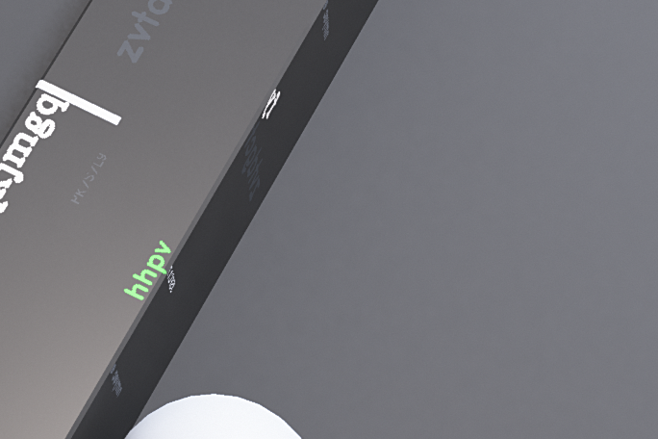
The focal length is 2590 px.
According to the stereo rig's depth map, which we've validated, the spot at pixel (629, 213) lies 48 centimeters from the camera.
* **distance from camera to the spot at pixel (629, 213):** 48 centimeters.
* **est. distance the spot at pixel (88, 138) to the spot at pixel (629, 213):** 10.3 centimeters.
